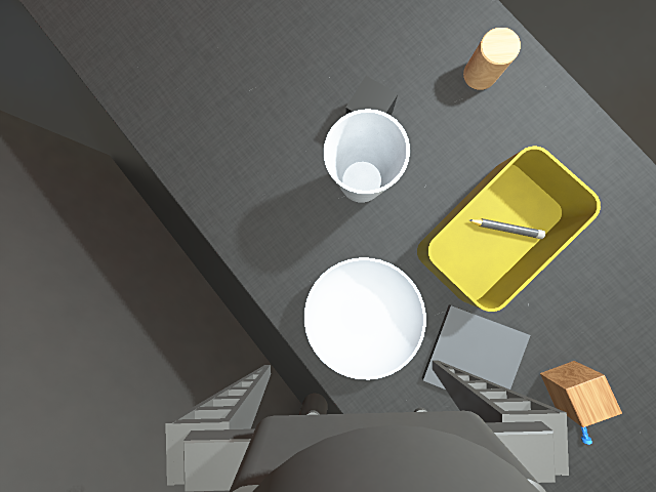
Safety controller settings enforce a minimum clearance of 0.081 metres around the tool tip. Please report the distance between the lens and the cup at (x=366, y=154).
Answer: 0.359 metres
